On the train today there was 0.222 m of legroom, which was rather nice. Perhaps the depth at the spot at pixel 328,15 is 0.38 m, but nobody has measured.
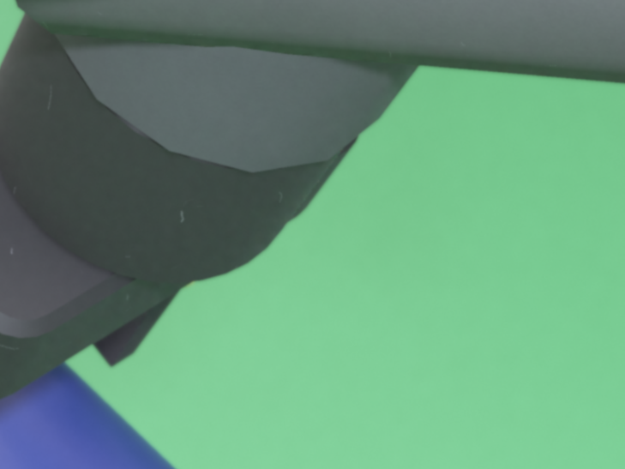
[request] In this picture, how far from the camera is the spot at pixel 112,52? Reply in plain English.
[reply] Approximately 0.393 m.
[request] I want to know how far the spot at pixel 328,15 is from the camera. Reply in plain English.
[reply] That's 0.35 m.
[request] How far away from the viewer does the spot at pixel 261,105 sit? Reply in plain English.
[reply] Roughly 0.39 m.
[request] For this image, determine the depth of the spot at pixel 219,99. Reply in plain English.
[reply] Its depth is about 0.389 m.
